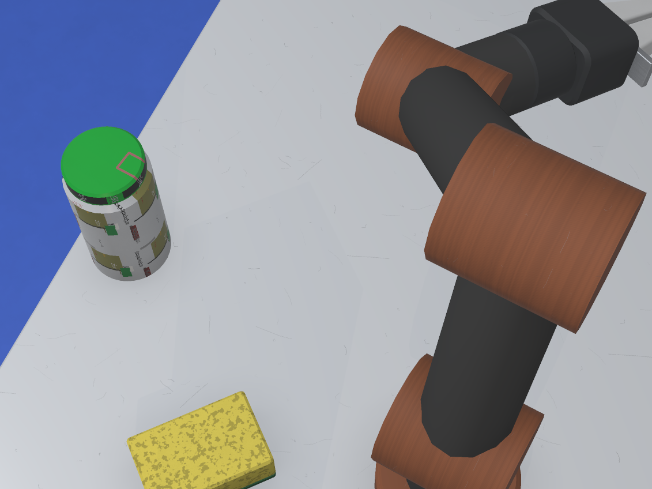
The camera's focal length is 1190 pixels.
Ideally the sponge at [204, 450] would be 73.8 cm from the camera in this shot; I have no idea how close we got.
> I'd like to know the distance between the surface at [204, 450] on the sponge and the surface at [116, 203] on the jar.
18.8 cm
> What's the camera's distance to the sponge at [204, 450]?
85.4 cm
